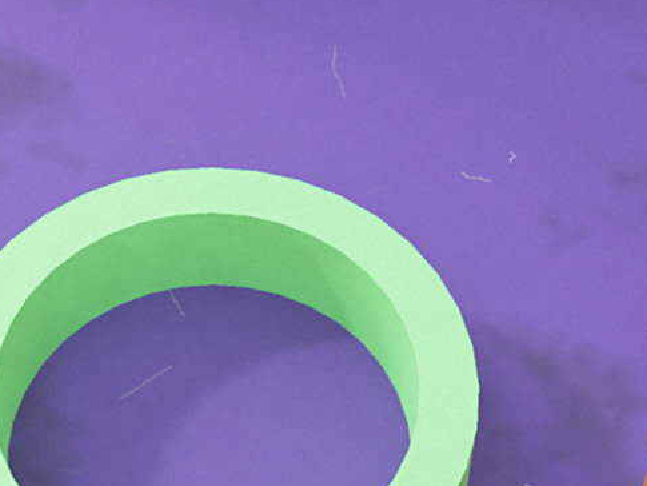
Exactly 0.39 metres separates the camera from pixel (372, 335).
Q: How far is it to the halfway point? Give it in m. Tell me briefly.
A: That comes to 0.195 metres.
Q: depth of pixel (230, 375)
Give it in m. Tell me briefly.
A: Depth: 0.392 metres.
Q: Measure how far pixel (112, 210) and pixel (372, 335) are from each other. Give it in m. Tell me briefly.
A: It comes to 0.056 metres.
